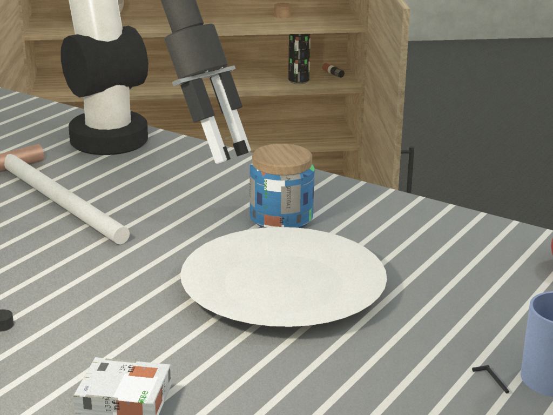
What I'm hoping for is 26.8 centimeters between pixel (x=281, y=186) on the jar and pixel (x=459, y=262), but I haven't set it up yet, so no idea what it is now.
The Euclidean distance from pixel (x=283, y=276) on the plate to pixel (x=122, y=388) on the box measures 32.1 centimeters.
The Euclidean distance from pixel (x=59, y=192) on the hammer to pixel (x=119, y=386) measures 50.1 centimeters.
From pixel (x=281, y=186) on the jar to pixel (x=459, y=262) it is 25.5 centimeters.
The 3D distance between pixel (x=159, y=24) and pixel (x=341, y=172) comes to 67.8 centimeters.
